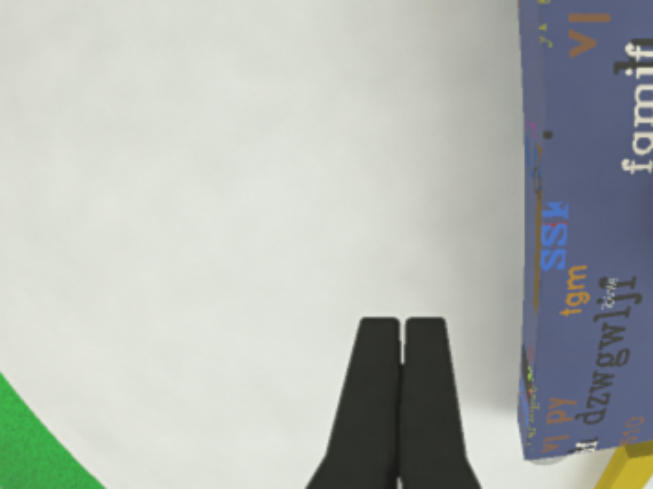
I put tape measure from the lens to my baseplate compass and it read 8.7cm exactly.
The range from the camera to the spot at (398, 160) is 14.8cm.
